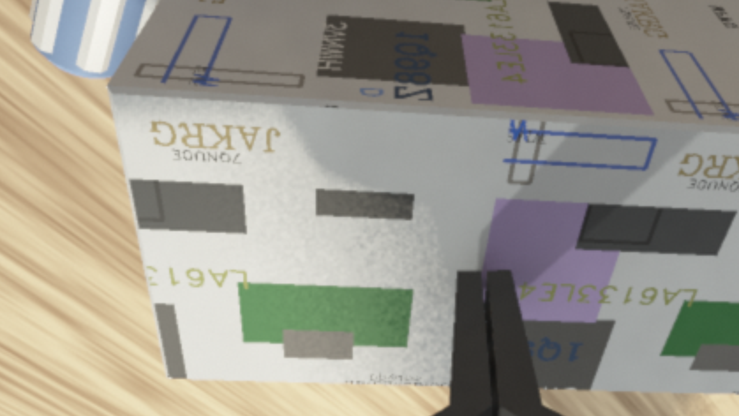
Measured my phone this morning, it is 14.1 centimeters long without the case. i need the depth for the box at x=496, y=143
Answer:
about 10.8 centimeters
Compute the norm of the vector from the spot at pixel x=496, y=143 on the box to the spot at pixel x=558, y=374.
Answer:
about 5.8 centimeters
